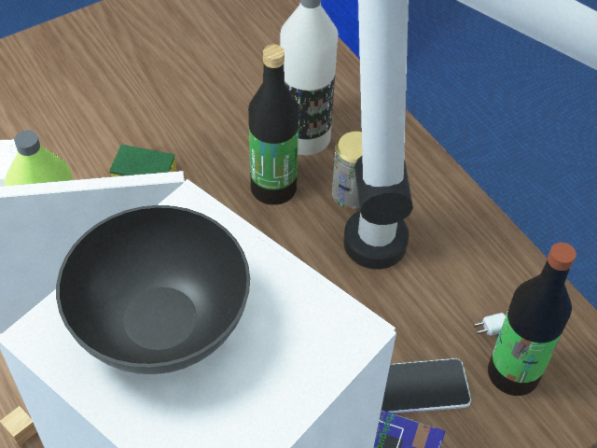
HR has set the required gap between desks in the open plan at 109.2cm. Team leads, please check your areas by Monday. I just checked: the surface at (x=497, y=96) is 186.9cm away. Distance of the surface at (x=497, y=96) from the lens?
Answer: 186.9cm
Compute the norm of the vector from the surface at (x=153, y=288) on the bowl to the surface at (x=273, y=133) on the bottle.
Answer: 43cm
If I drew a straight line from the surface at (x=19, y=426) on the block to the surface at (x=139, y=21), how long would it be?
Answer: 60.6cm
